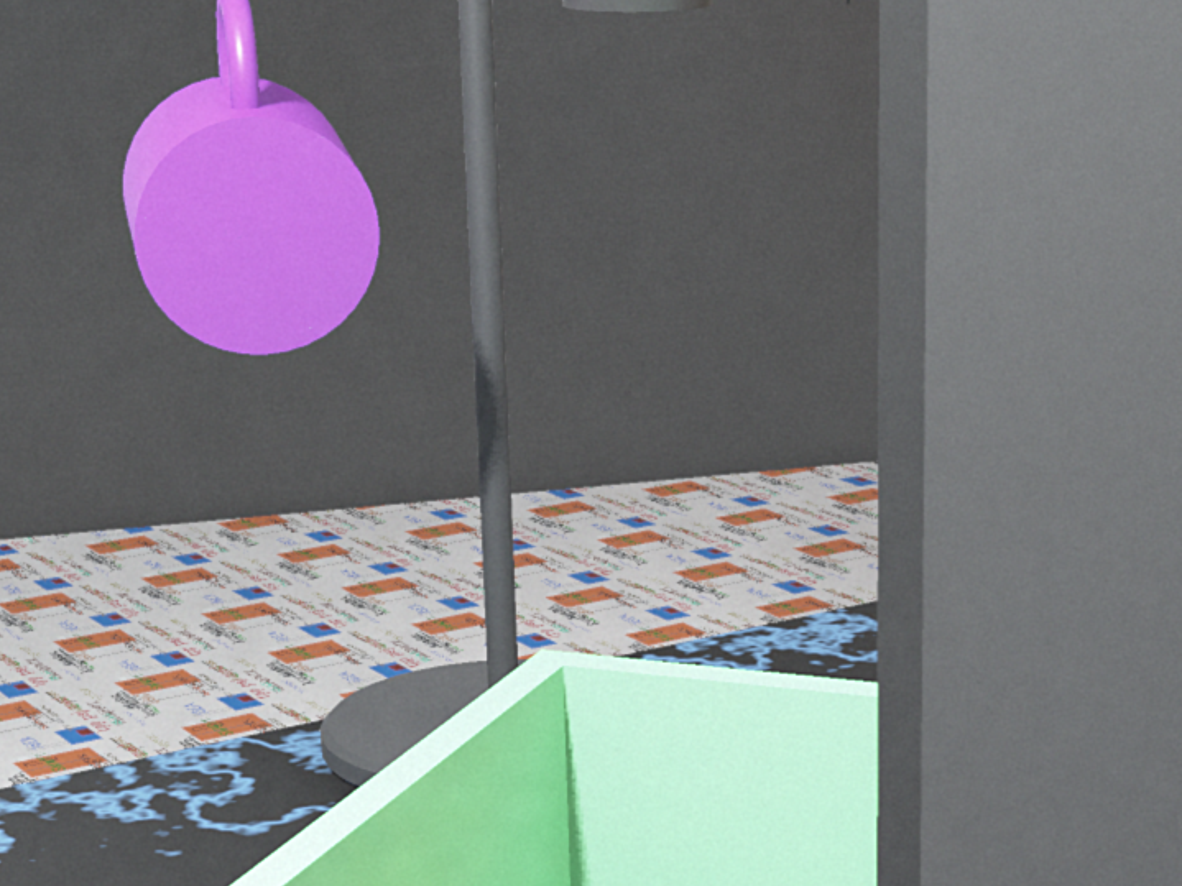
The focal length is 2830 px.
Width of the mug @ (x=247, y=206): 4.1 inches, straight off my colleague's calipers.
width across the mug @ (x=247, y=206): 4.1 inches
